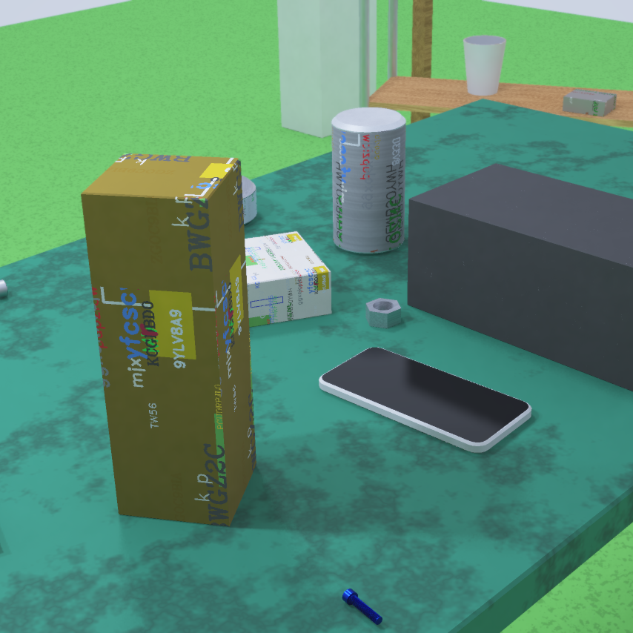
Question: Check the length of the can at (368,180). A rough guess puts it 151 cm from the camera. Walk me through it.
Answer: Distance ≈ 103.6 cm
Endpoints: (368, 107), (368, 255)
Span in pixels = 255 - 107 = 148 px
Focal length ≈ 1150 px
True span = distance * span in pixels / focal length = 103.6 * 148 / 1150 = 13.3 cm
